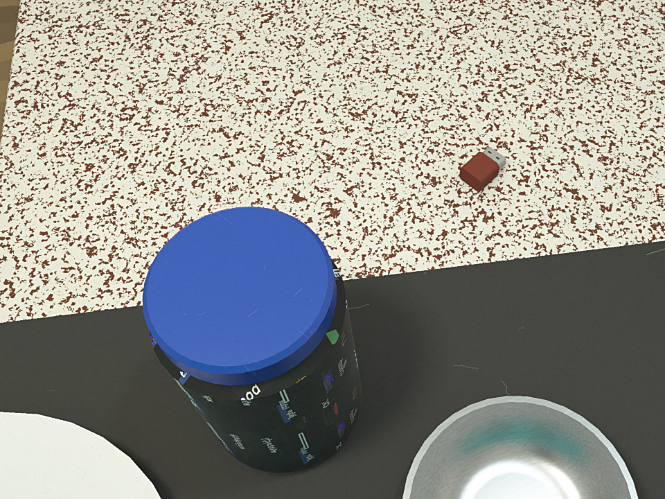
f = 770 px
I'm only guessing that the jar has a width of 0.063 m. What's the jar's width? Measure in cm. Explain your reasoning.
Distance from the camera ~ 28.7 cm
Endpoints: (164, 367), (348, 315)
Apparent size = sqrt((348 - 164)**2 + (367 - 315)**2) = 191 px
Real size = distance from the camera * apparent size / focal length = 28.7 * 191 / 770 = 7.1 cm
